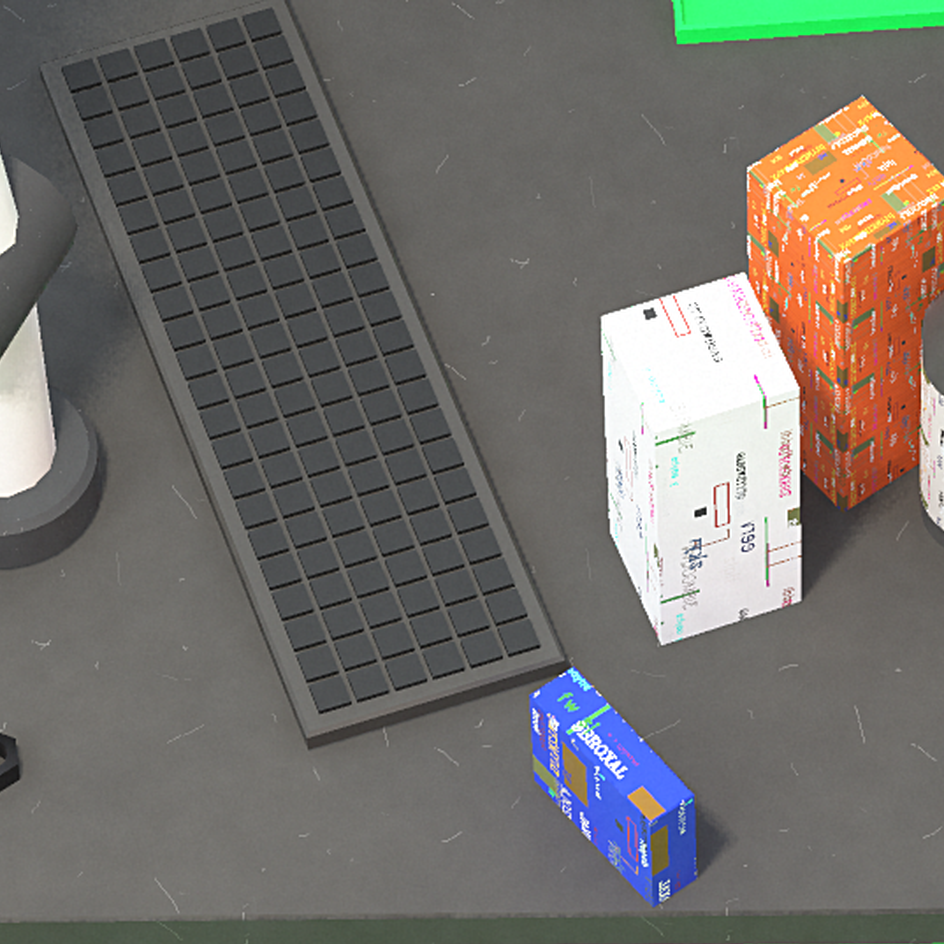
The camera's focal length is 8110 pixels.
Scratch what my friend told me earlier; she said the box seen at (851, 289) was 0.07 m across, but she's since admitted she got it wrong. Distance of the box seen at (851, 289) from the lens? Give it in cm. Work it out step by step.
Actual size ≈ 8.4 cm
Edges: (760, 304), (929, 304)
Size in pixels = 929 - 760 = 169 px
Distance = focal length × actual size / size in pixels = 8110 × 8.4 / 169 = 403.1 cm
